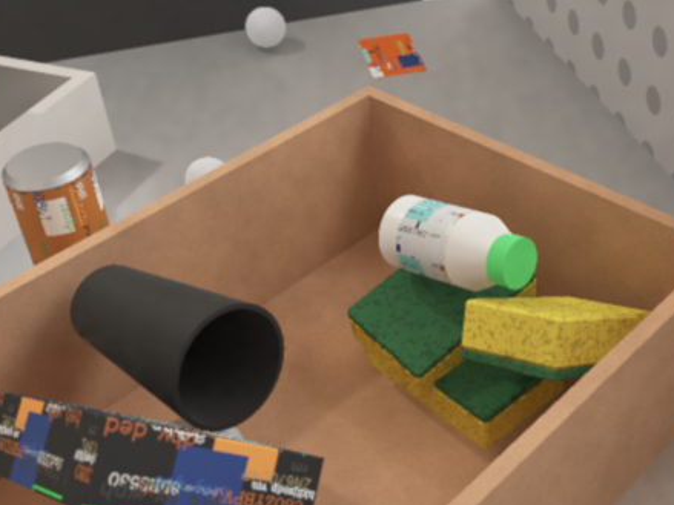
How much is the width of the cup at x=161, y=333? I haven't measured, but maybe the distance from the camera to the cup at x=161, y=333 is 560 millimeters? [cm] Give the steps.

Distance from the camera ≈ 51.6 cm
Edge pixels: (157, 397), (191, 285)
Apparent size = √((191 − 157)² + (397 − 285)²) = 117 px
Focal length ≈ 1010 px
Physical size = distance from the camera × apparent size ÷ focal length = 51.6 × 117 ÷ 1010 = 6.0 cm
